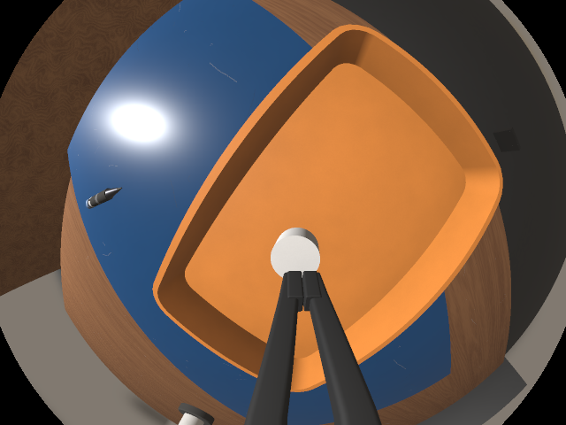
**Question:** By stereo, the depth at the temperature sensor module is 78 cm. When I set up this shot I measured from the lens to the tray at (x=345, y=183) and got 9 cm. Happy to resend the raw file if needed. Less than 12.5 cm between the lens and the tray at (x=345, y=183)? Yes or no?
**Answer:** Yes

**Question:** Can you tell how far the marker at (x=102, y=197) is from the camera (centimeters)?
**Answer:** ~10.7 cm

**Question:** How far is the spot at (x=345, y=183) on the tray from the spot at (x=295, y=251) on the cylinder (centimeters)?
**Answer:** ~4.1 cm

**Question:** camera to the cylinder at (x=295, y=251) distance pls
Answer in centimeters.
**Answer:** ~8.3 cm

